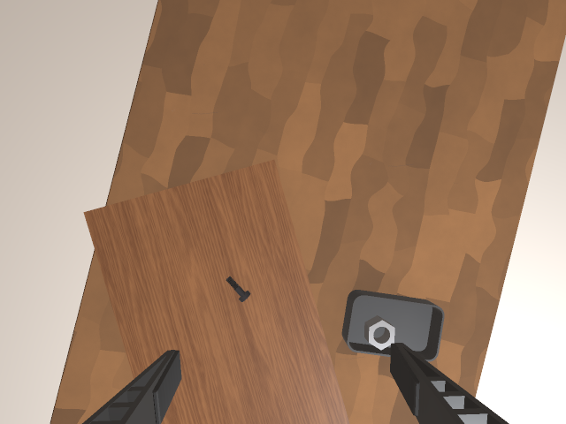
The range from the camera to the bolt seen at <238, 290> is 37 cm.
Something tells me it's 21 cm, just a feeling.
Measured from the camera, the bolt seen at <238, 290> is 37 cm away.
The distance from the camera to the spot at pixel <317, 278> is 39 cm.
